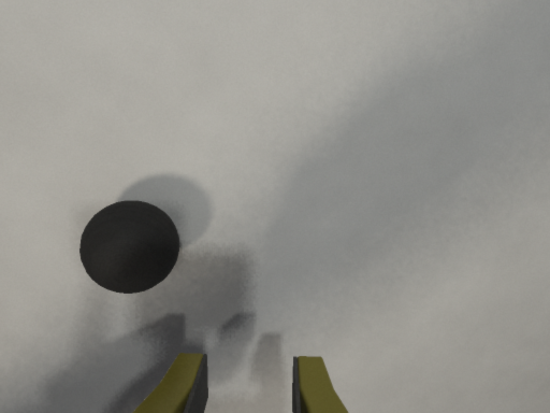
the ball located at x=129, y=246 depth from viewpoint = 14.4 centimeters
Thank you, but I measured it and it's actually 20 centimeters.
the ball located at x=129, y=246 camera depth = 20 centimeters
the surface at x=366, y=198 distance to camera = 27.9 centimeters
